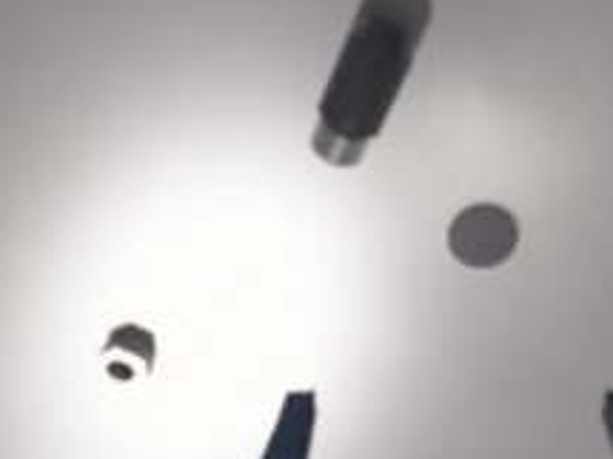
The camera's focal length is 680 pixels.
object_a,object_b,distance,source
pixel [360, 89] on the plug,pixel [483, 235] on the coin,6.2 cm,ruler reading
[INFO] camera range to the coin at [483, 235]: 20 cm
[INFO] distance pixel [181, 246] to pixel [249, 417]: 7.2 cm
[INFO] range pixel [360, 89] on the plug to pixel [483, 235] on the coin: 6.2 cm
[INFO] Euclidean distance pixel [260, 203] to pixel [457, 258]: 6.2 cm
